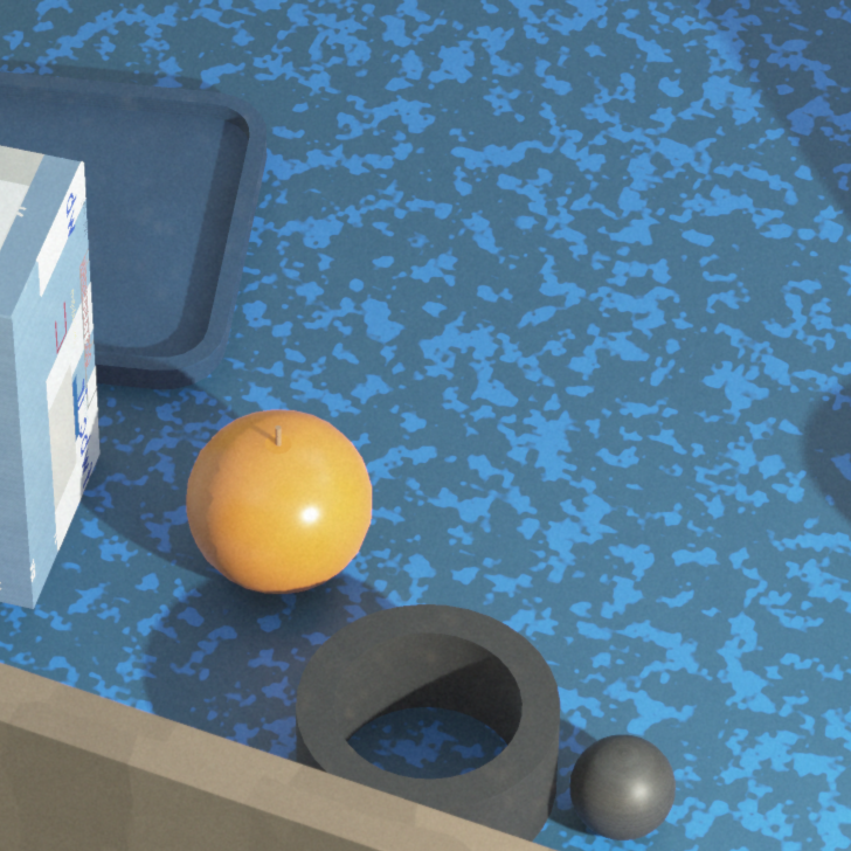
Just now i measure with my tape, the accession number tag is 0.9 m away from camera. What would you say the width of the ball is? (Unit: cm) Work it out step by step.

Distance ≈ 198.0 cm
Endpoints: (569, 787), (675, 787)
Size in the image = 675 - 569 = 106 px
Focal length ≈ 4930 px
Physical size = distance · size in the image / focal length = 198.0 · 106 / 4930 = 4.3 cm
